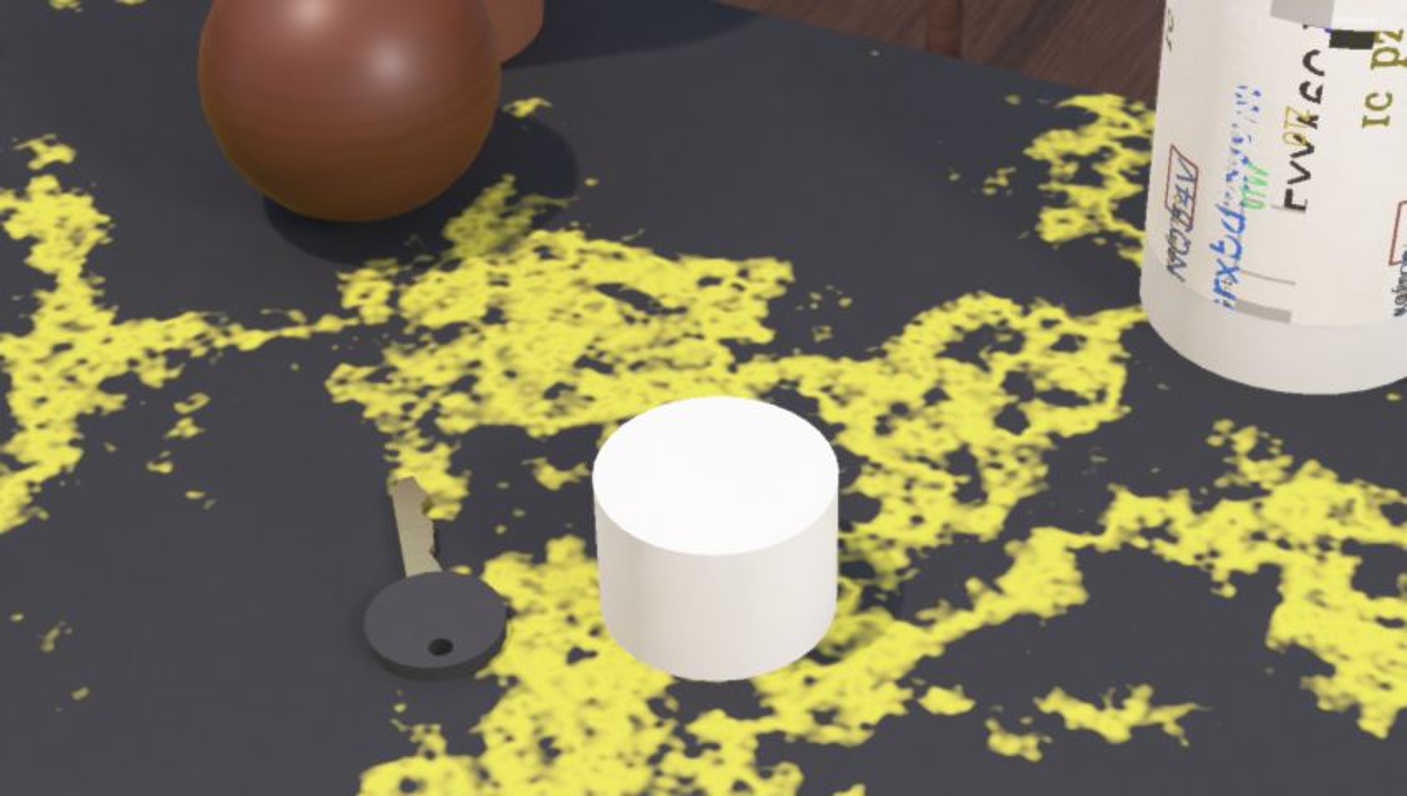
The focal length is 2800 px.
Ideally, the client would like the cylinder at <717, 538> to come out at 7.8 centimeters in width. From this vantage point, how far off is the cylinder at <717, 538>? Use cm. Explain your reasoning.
True size: about 3.7 cm
Edges: (598, 538), (837, 538)
Size in the image = 837 - 598 = 239 px
Depth = focal length * true size / size in the image = 2800 * 3.7 / 239 = 43.3 cm
